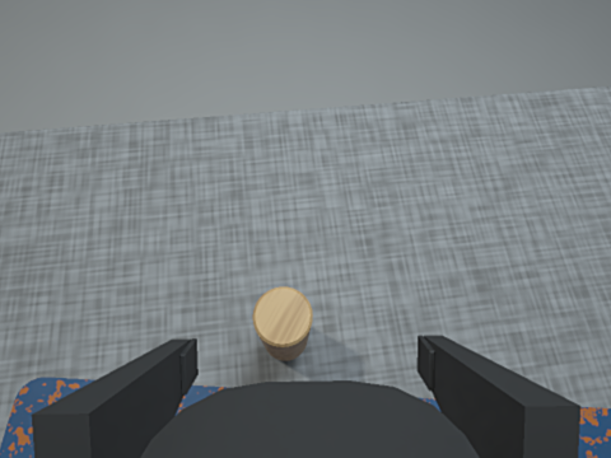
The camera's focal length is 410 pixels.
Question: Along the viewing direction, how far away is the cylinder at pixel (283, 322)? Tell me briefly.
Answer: About 0.206 m.

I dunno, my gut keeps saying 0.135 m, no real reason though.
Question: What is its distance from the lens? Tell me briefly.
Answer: Somewhere near 0.206 m.

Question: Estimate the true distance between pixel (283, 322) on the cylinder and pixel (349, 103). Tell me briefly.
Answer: That's roughly 1.238 m.

